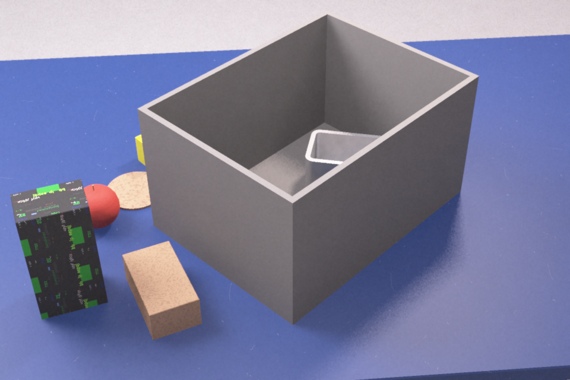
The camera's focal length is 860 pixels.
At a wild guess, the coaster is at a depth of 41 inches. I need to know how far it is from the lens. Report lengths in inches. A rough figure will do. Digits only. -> 55
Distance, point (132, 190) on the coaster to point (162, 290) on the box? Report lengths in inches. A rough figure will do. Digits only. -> 11
